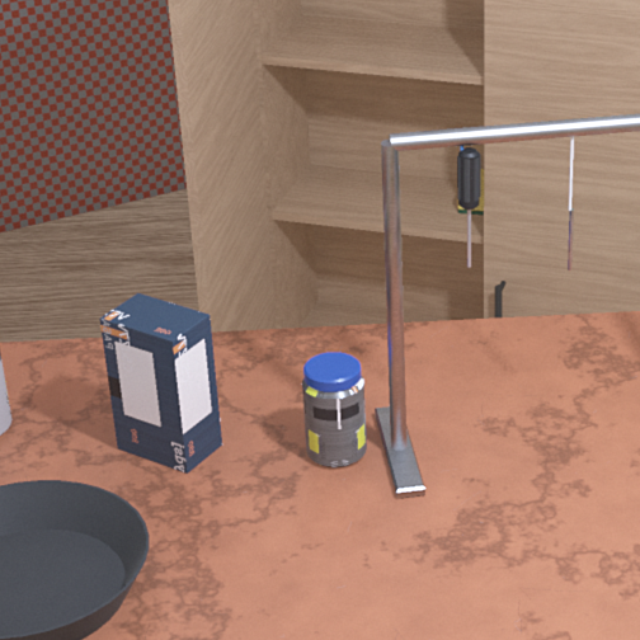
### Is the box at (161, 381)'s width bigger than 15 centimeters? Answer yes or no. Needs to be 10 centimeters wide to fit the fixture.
No

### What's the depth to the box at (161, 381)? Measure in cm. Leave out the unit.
169

